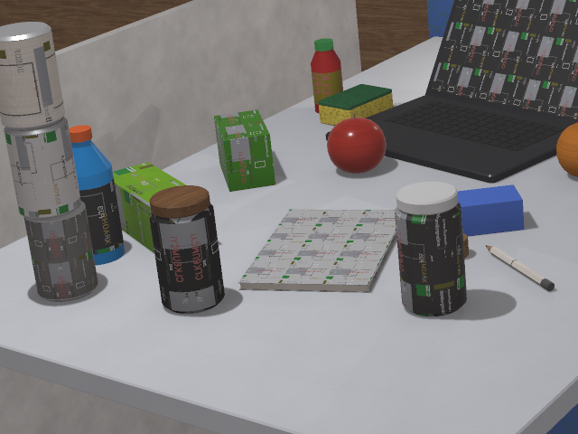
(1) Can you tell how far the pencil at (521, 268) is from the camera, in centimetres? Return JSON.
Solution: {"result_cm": 167}
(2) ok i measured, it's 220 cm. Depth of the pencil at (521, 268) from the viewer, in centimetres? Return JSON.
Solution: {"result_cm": 220}
